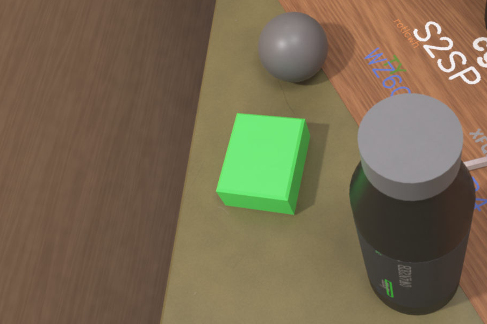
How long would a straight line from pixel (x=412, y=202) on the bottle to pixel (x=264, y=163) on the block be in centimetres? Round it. 13
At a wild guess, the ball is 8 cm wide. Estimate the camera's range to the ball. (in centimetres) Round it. 33
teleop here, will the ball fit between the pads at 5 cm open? Yes
